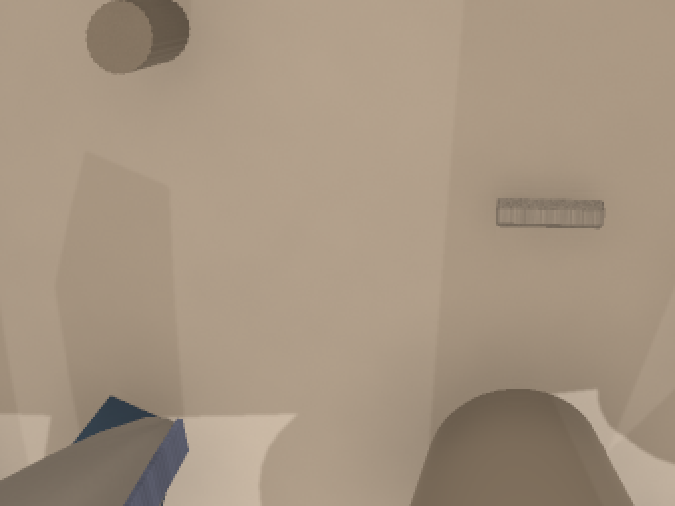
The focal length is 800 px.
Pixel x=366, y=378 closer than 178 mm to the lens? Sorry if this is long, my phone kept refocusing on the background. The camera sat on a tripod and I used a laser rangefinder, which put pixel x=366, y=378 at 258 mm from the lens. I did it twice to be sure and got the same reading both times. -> No
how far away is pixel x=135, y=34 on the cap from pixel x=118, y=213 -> 69 mm
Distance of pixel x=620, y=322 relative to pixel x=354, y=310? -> 84 mm
